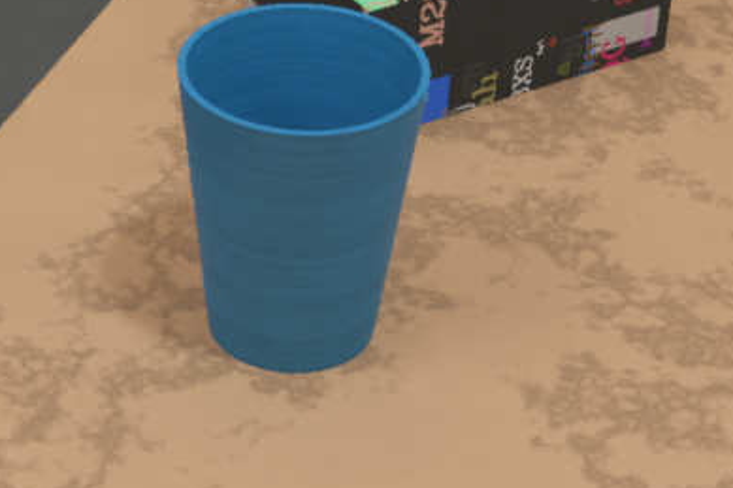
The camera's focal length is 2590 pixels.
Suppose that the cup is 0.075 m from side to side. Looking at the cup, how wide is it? 0.075 m
